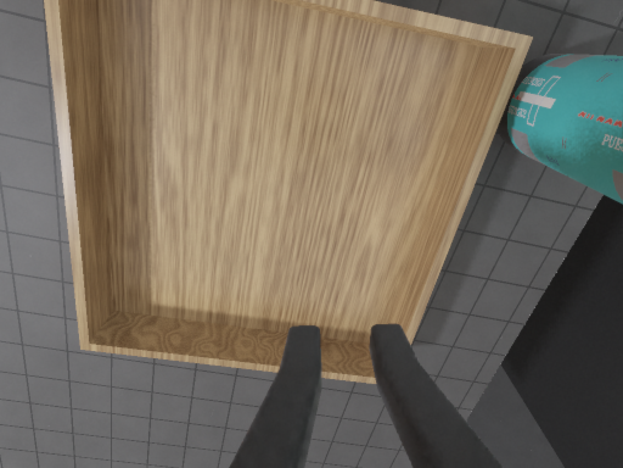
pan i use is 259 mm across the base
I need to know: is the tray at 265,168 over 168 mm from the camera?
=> yes
